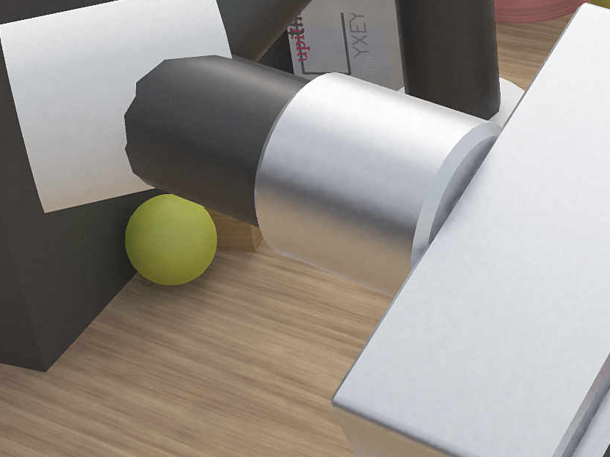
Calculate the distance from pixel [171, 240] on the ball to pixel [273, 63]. ~0.173m
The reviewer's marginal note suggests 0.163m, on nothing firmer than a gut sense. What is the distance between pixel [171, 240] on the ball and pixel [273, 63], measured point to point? ~0.173m
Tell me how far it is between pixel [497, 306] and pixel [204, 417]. ~0.28m
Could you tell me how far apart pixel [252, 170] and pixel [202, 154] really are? ~0.018m
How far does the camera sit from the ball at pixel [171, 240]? ~0.73m
